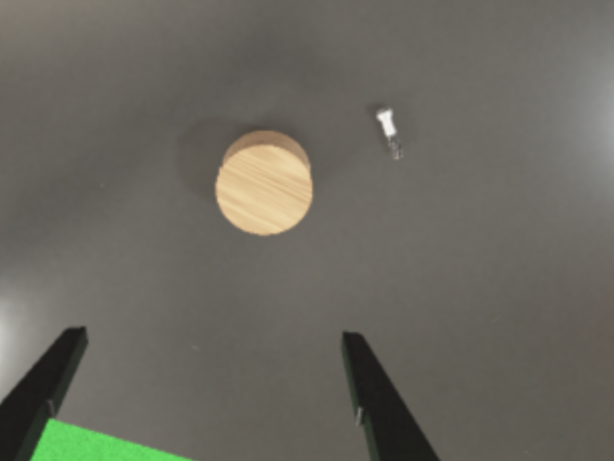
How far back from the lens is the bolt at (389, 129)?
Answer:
26.8 centimetres
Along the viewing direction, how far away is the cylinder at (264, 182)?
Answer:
25.8 centimetres
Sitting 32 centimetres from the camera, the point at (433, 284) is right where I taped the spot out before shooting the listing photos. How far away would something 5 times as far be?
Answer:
160 centimetres
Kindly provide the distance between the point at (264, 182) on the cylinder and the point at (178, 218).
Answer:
6.5 centimetres
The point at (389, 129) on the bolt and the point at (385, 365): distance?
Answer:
15.8 centimetres
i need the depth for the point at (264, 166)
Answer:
25.5 centimetres
